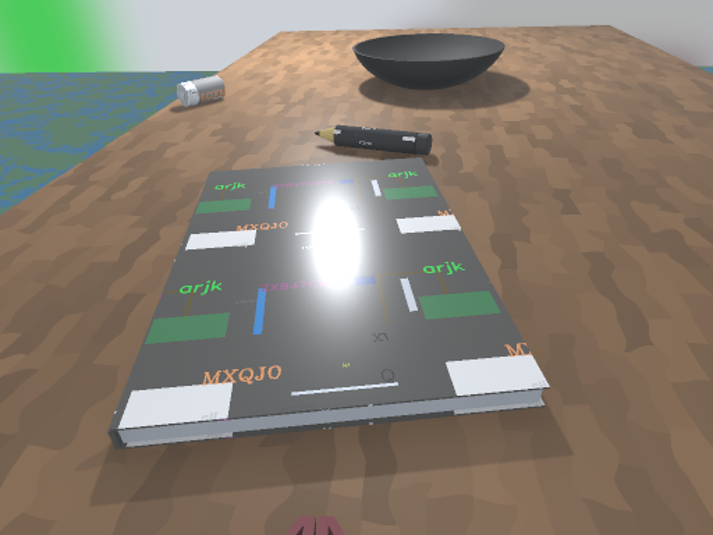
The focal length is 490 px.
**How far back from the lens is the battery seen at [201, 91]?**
About 57.4 centimetres

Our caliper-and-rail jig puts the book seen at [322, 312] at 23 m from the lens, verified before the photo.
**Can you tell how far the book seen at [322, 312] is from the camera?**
Roughly 23.2 centimetres. The 23 m figure must have the wrong number or unit.

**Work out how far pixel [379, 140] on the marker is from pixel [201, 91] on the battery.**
About 26.6 centimetres

